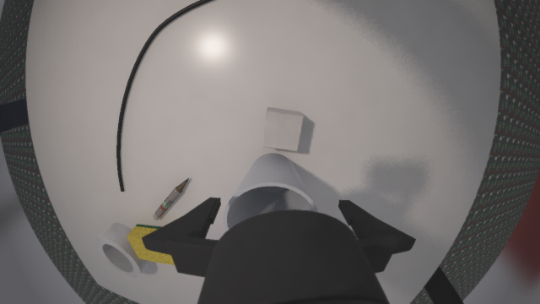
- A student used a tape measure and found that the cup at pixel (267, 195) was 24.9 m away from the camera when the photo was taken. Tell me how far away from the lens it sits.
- It looks closer to 24.9 cm, so I'd double-check that 24.9 m.
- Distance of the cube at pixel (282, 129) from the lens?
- 19.5 cm
